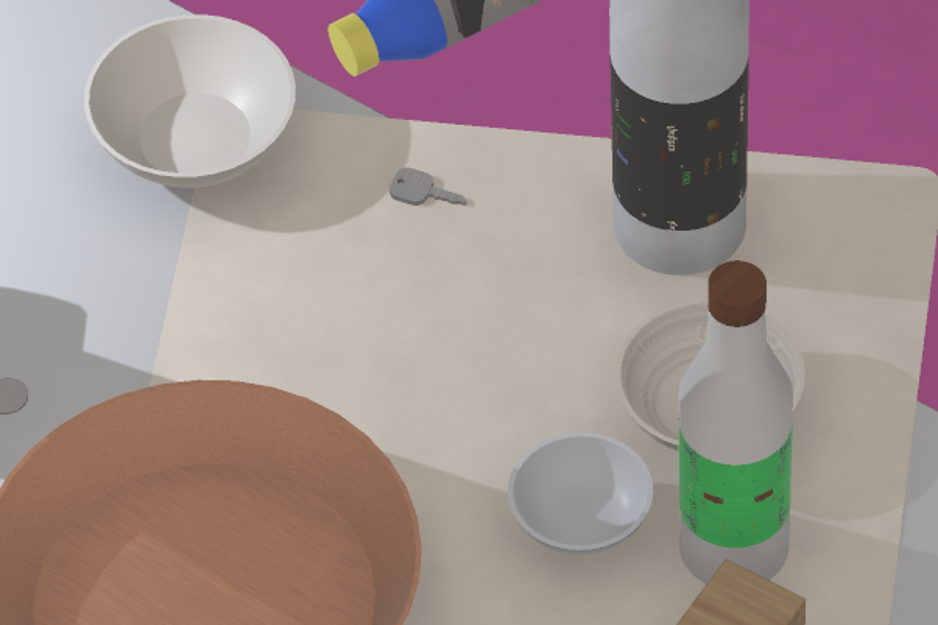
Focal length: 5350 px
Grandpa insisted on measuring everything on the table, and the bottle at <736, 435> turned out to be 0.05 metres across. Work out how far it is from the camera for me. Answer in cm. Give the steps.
Physical size = 5.0 cm (given)
Endpoints: (680, 422), (792, 422)
Size in the image = 792 - 680 = 112 px
Distance = focal length · physical size / size in the image = 5350 · 5.0 / 112 = 238.8 cm
